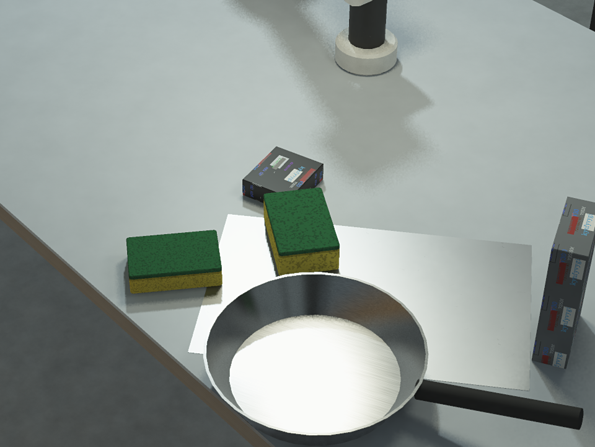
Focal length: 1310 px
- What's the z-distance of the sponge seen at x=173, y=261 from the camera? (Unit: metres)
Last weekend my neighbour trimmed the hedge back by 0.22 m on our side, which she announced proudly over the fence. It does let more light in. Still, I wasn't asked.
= 1.53
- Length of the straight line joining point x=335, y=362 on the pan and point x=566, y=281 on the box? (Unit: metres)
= 0.27
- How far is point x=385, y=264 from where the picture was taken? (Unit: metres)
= 1.57
